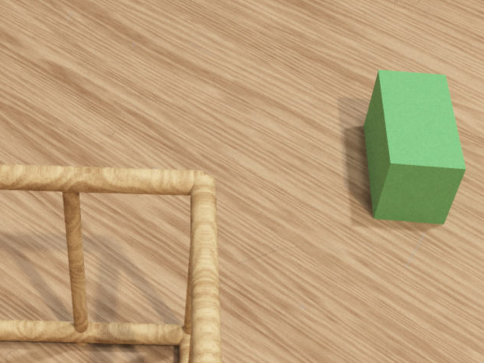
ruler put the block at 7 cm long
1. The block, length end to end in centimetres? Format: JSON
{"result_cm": 7}
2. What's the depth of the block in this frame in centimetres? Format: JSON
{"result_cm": 35.2}
